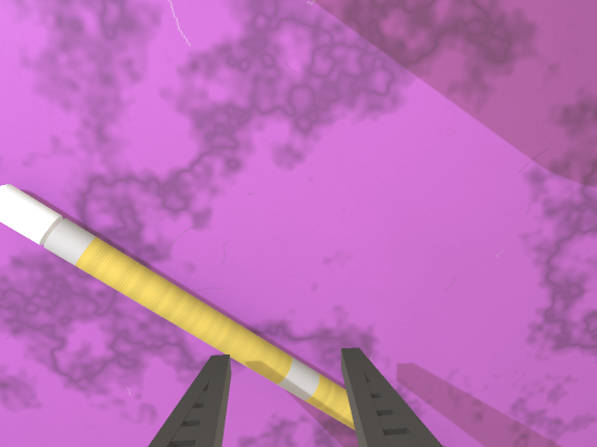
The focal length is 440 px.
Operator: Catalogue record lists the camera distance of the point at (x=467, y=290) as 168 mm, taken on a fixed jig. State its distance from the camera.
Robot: 168 mm.
